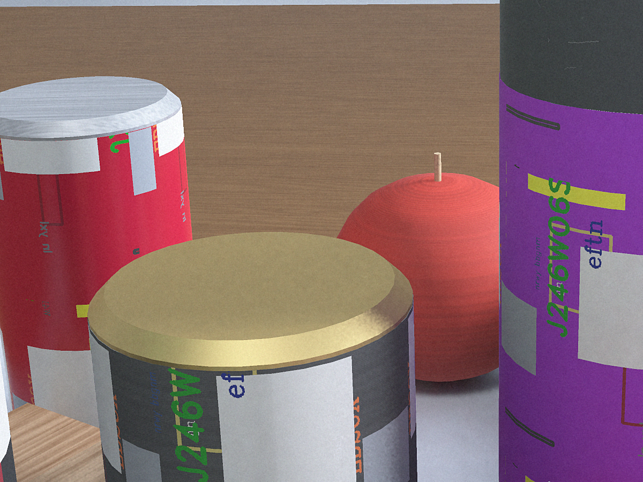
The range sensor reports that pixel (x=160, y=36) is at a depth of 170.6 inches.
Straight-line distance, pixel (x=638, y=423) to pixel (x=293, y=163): 104.4 inches.
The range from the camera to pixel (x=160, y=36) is 170.6 inches.
